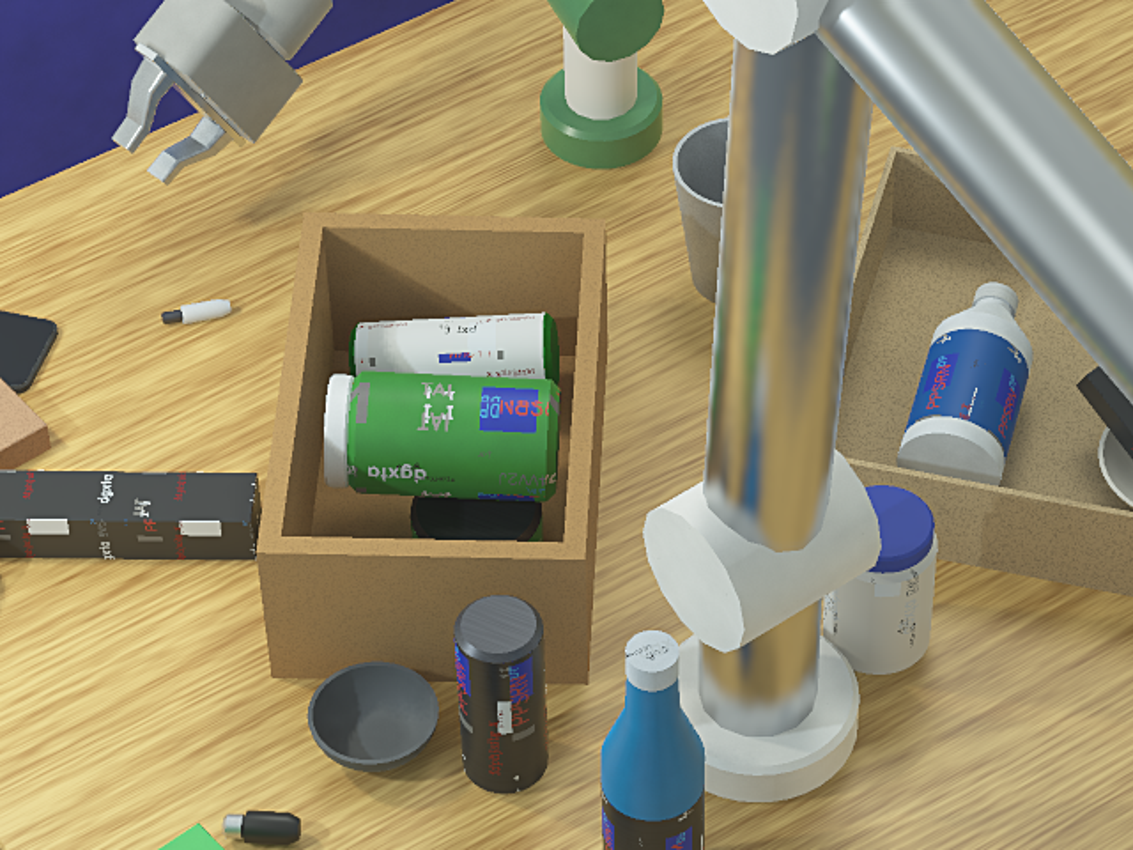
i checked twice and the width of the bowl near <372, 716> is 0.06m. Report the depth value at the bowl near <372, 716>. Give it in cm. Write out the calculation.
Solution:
Real size ≈ 6.0 cm, as given
Endpoints: (308, 717), (438, 717)
Apparent size = 438 - 308 = 130 px
Focal length ≈ 3730 px
Distance = focal length * real size / apparent size = 3730 * 6.0 / 130 = 172.2 cm
